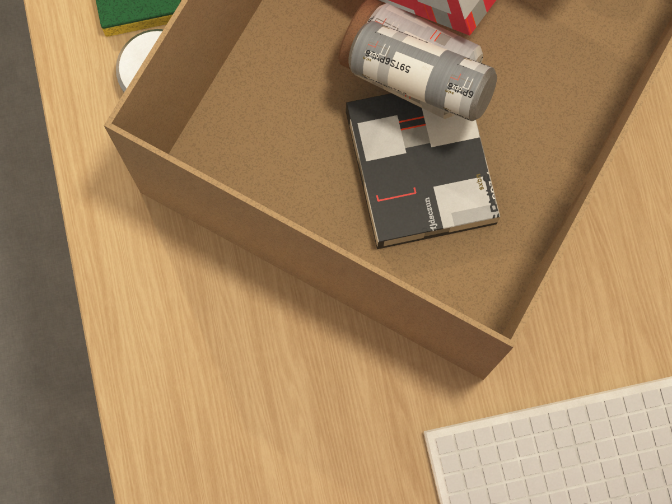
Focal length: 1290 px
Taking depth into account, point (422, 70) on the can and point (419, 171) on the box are 6 in apart.
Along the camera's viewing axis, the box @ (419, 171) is 51 in out.
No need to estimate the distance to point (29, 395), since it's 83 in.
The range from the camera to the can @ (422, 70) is 47 in.
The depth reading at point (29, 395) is 83 in.
